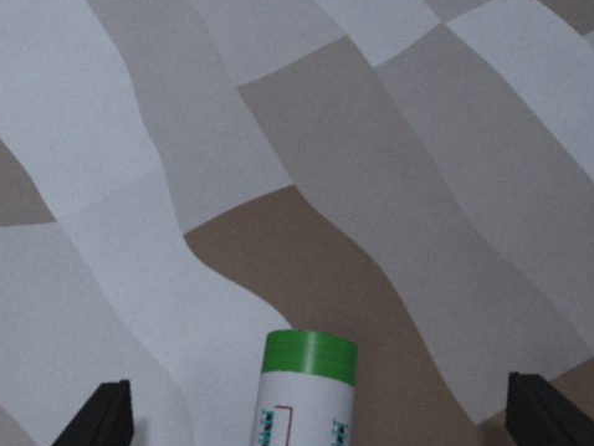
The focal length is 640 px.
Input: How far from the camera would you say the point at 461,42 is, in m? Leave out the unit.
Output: 0.248
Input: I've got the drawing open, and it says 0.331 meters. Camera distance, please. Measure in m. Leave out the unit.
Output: 0.331
